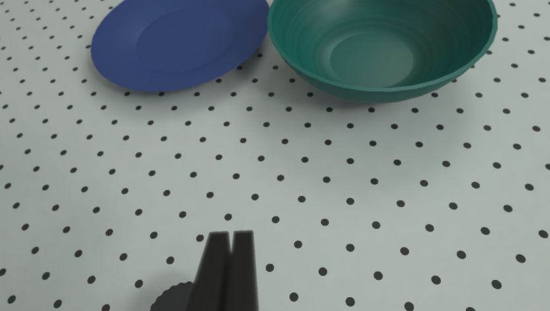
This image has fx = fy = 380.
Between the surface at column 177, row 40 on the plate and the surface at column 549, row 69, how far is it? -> ~30.9 centimeters
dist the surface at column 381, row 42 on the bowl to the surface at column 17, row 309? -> ~32.2 centimeters
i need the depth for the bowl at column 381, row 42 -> ~32.4 centimeters
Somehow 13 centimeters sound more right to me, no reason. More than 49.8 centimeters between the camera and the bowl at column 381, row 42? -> Nope
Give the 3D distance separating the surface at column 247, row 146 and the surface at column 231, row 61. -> ~7.9 centimeters
